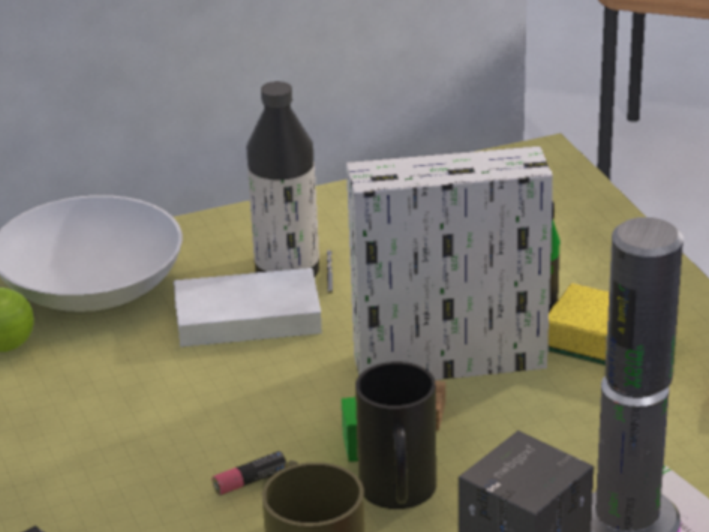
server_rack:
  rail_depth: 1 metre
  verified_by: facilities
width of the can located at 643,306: 0.05 metres
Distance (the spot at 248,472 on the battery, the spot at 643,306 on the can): 0.43 metres
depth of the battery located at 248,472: 1.69 metres
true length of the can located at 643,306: 0.14 metres
